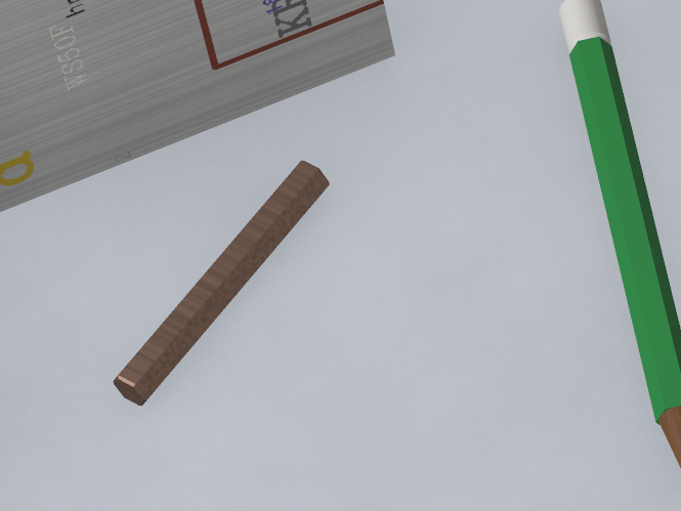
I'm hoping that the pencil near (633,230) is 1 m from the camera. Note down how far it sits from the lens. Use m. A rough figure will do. 0.9 m.
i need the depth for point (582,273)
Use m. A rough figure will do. 0.9 m from the camera.
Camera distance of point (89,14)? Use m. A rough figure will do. I'd estimate 0.9 m.
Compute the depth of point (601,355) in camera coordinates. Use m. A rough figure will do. Point (601,355) sits about 0.89 m away.
